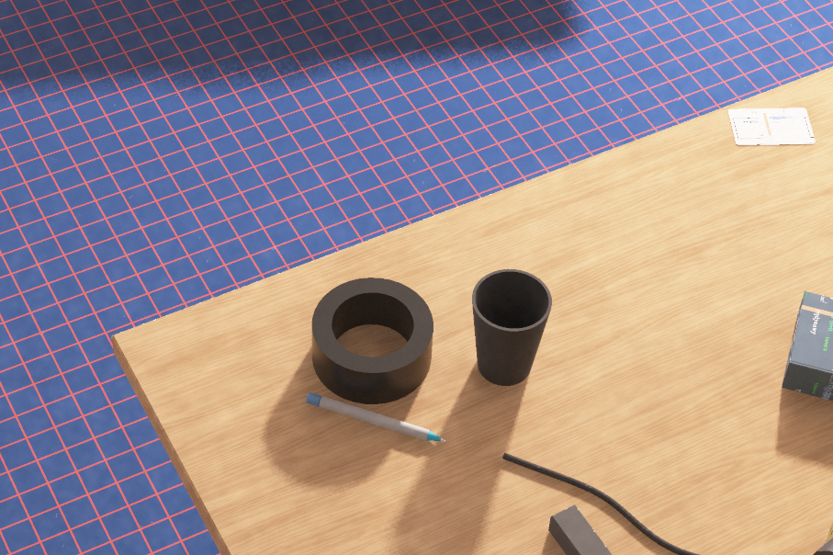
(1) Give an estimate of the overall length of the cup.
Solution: Approximately 0.11 metres.
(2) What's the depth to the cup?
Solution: Somewhere near 1.72 metres.
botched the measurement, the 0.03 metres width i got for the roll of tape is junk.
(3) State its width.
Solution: The roll of tape: about 0.11 metres.
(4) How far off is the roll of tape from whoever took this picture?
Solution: It's 1.67 metres away.
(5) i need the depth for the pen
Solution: Somewhere near 1.68 metres.
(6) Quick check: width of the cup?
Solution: About 0.06 metres.
